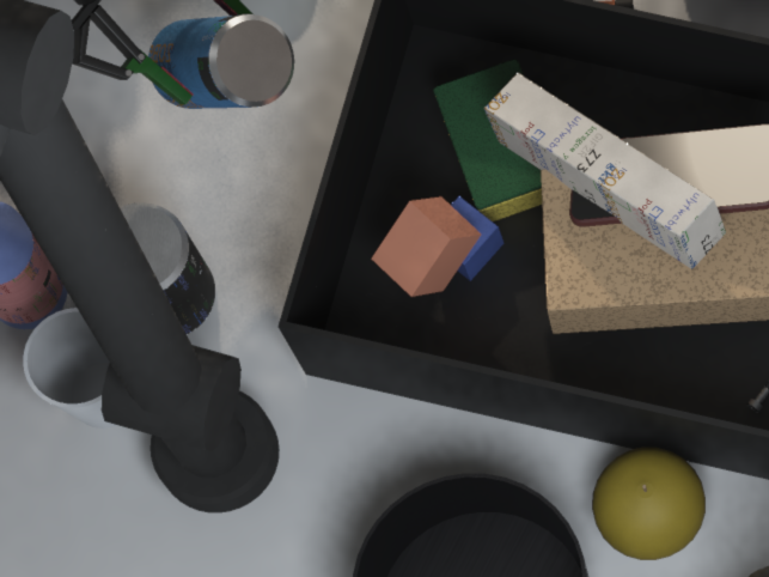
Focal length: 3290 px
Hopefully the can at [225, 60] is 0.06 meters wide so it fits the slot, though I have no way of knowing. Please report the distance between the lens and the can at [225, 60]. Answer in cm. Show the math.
True span ≈ 6.4 cm
Opposite edges: (220, 17), (222, 107)
Span in pixels = √((222 − 220)² + (107 − 17)²) = 90 px
Distance from the camera = focal length × true span / span in pixels = 3290 × 6.4 / 90 = 234.0 cm
